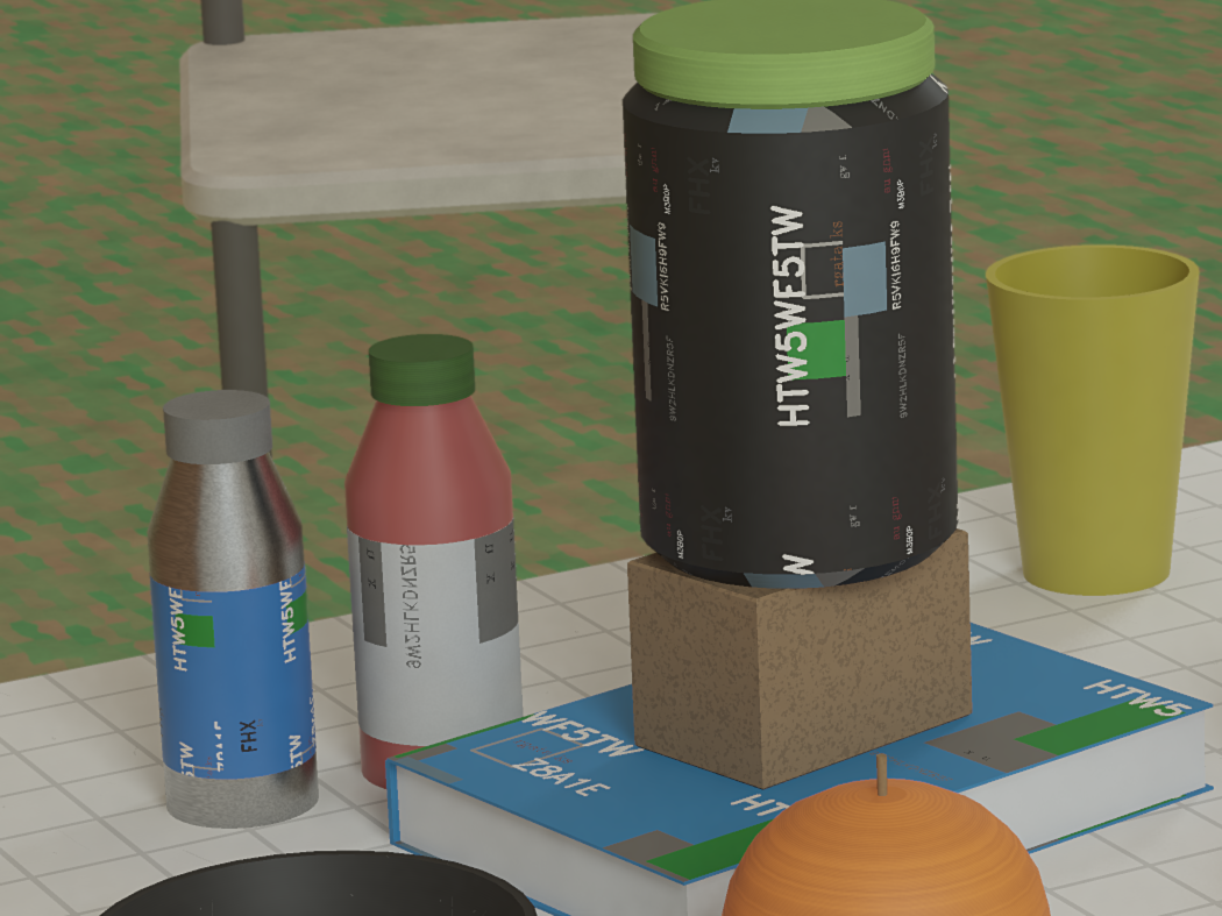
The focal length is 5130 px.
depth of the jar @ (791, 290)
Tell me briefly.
136 cm or so.

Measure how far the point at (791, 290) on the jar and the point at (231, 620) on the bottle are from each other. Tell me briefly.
Just about 20 cm.

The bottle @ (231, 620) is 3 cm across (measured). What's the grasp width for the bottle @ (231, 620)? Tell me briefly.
3 cm wide.

